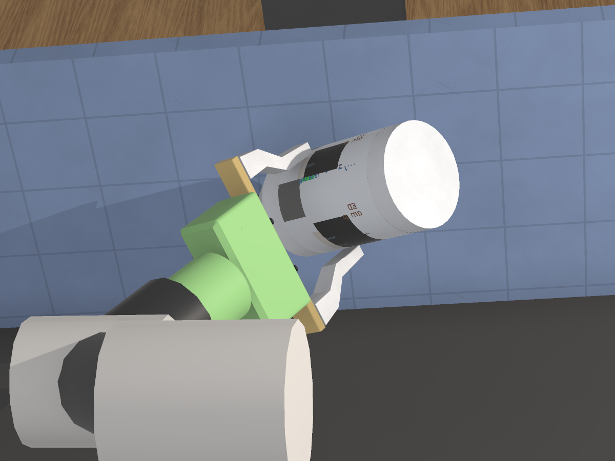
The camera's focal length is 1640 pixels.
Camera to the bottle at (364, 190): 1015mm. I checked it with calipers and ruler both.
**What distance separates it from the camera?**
1015mm

